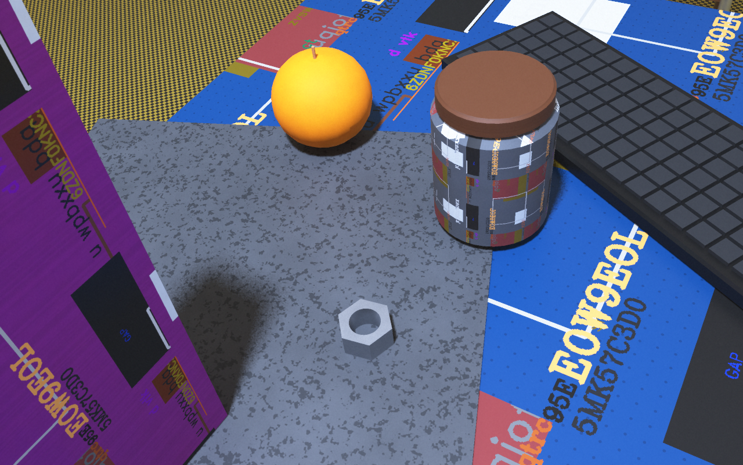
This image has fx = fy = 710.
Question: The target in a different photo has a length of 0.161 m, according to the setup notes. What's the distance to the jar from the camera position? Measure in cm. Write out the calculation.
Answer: Physical size ≈ 13.1 cm
Opposite edges: (494, 50), (494, 246)
Apparent size = 246 − 50 = 196 px
Distance from the camera = focal length × physical size ÷ apparent size = 710 × 13.1 ÷ 196 = 47.5 cm
